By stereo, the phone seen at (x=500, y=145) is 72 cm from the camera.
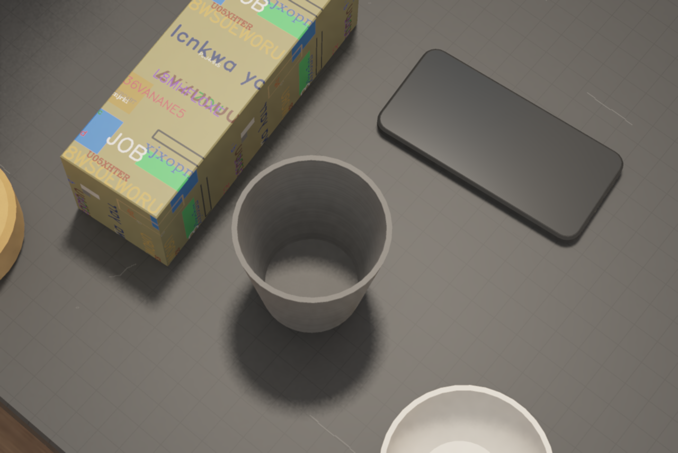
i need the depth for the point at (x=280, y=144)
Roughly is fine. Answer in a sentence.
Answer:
It's 73 cm away.
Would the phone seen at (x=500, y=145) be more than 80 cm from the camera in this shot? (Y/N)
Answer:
N
